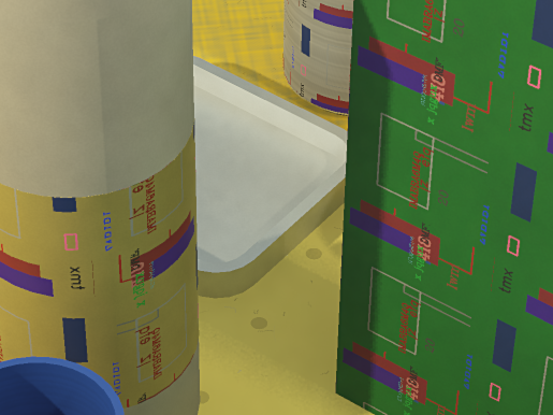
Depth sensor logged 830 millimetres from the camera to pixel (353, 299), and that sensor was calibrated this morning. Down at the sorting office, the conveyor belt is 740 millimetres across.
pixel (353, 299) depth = 830 millimetres.
